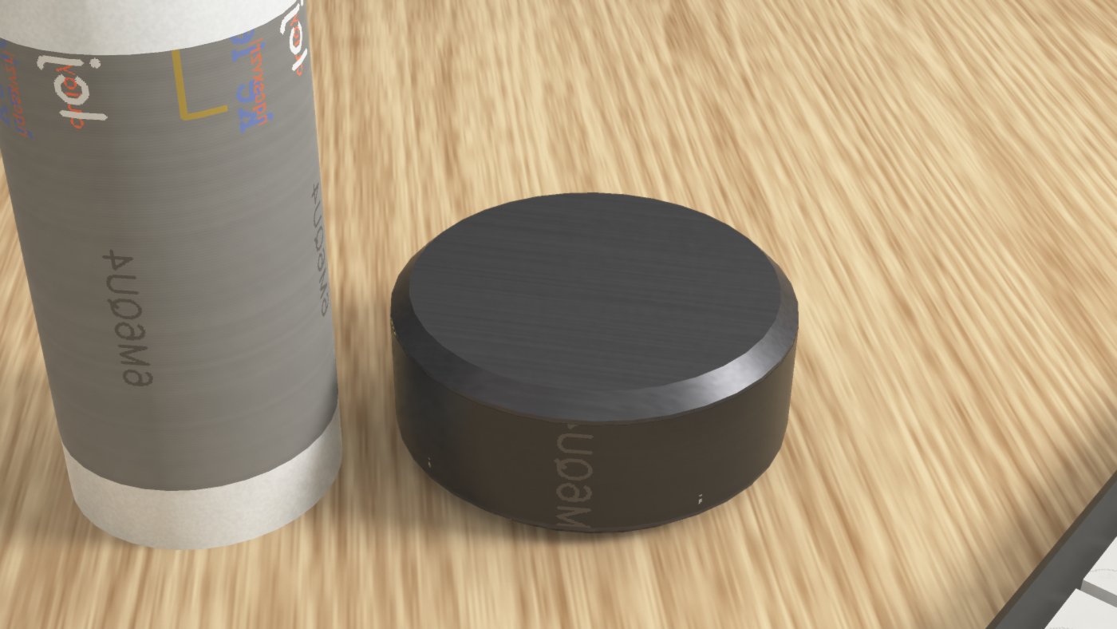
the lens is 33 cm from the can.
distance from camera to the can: 33 cm
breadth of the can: 8.9 cm
